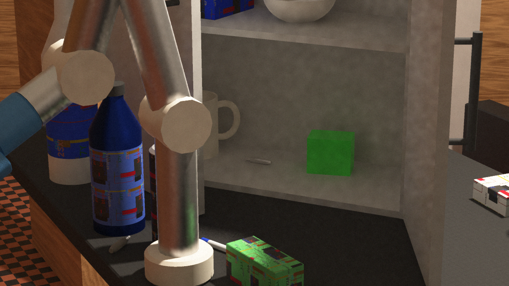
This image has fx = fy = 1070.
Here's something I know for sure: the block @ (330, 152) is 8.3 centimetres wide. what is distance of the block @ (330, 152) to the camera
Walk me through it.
Physical span ≈ 8.3 cm (as stated)
Opposite edges: (307, 151), (354, 154)
Apparent span = √((354 - 307)² + (154 - 151)²) = 47 px
Distance = focal length × physical span / apparent span = 1070 × 8.3 / 47 = 189.0 cm
